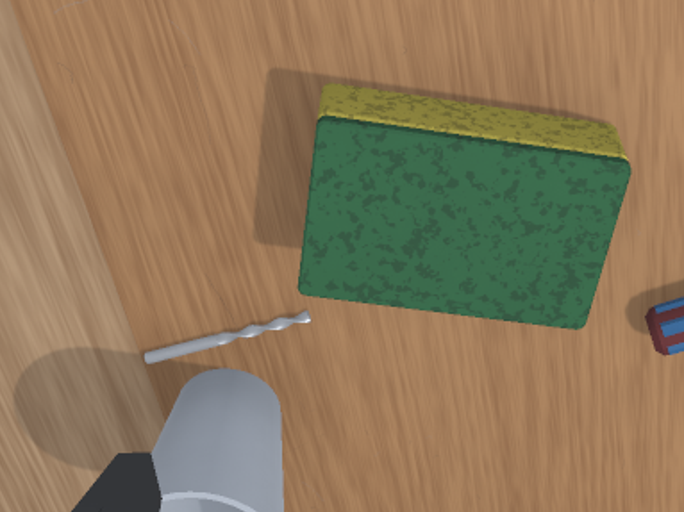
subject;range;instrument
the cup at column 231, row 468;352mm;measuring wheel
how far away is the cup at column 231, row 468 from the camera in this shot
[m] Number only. 0.352
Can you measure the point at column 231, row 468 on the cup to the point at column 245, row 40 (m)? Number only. 0.135
